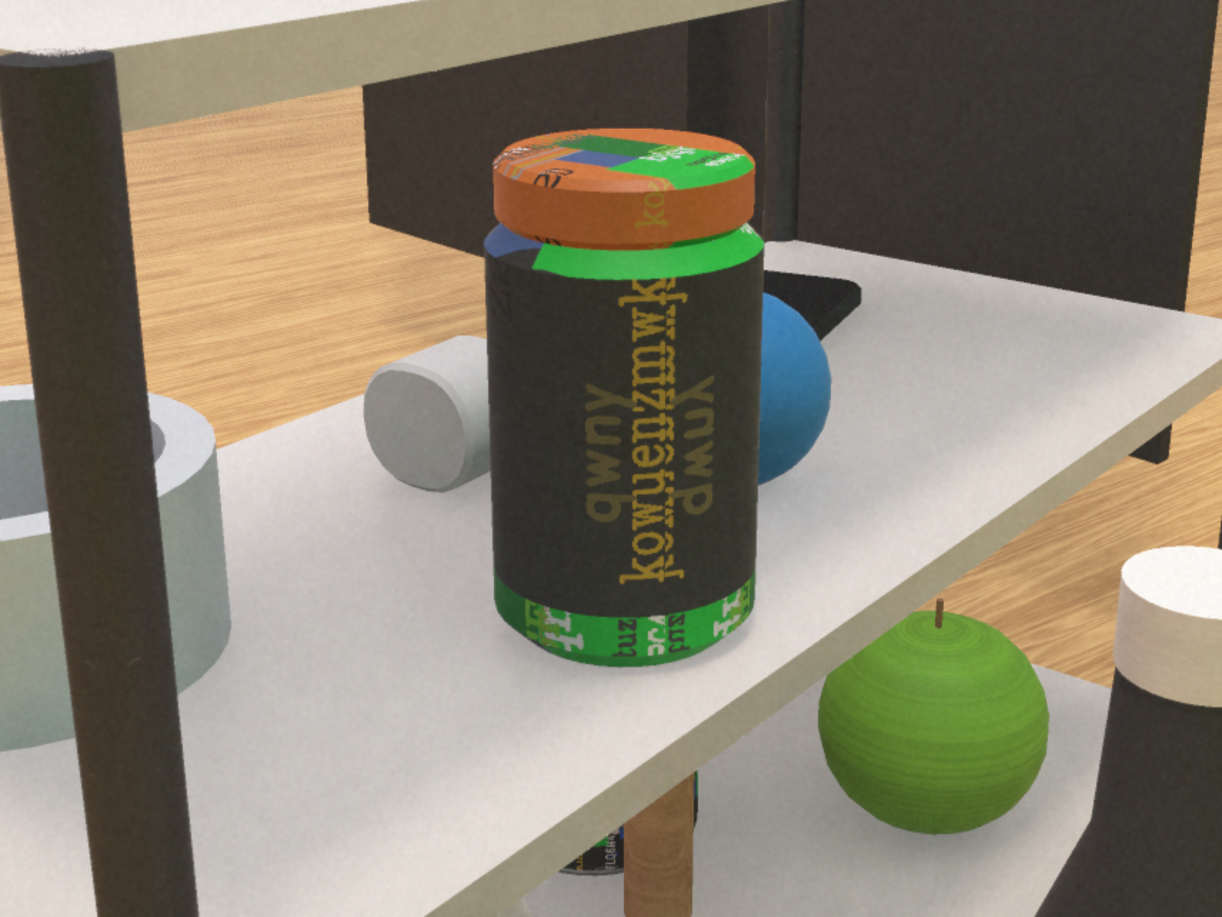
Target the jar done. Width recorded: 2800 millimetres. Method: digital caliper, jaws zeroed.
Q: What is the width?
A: Roughly 61 millimetres. The 2800 millimetres figure must have the wrong number or unit.
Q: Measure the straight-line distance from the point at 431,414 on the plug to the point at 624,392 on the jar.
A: 127 millimetres.
